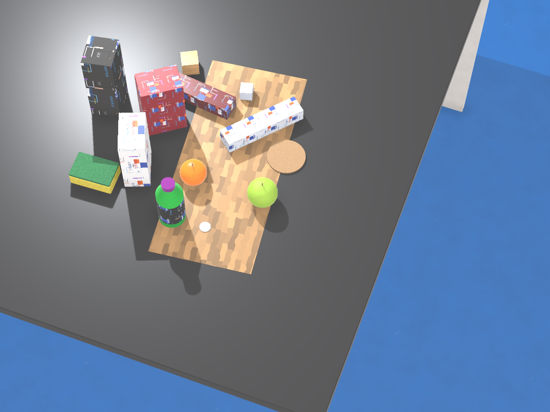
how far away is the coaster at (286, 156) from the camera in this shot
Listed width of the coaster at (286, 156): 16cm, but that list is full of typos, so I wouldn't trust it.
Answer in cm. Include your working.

Real size ≈ 8.6 cm
Edge pixels: (267, 156), (305, 156)
Size in the image = 305 - 267 = 38 px
Focal length ≈ 1270 px
Depth = focal length * real size / size in the image = 1270 * 8.6 / 38 = 287.4 cm
